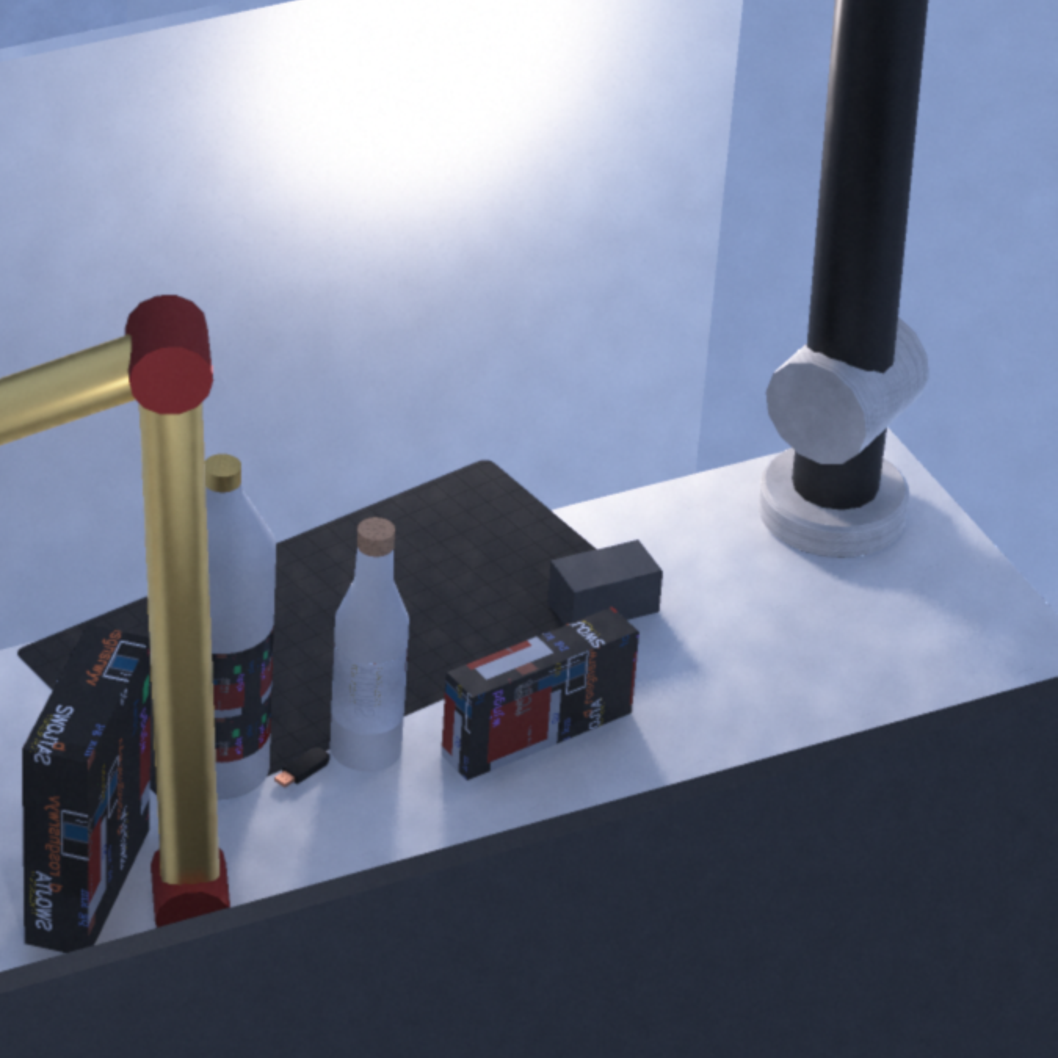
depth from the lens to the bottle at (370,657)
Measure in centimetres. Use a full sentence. The camera sees the bottle at (370,657) at a depth of 359 cm.
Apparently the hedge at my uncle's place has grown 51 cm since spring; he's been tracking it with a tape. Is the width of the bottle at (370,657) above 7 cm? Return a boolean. False
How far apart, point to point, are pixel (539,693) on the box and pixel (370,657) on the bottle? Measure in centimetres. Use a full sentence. The distance from pixel (539,693) on the box to pixel (370,657) on the bottle is 16 cm.
